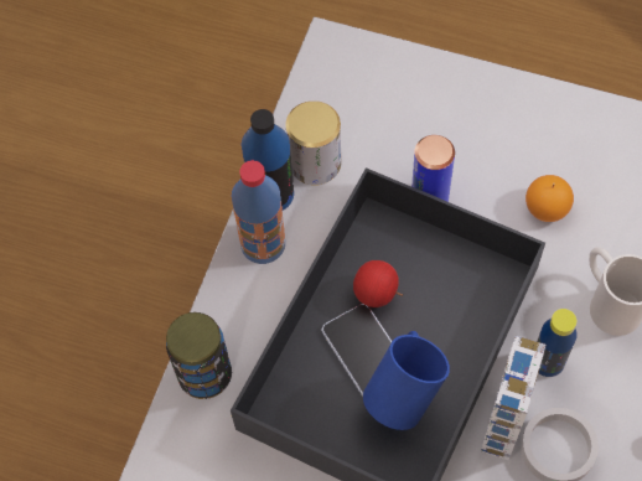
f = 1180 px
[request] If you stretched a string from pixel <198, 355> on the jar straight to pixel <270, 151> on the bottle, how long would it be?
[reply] Around 0.28 m.
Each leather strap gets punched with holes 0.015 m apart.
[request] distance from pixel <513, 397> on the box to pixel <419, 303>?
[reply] Around 0.28 m.
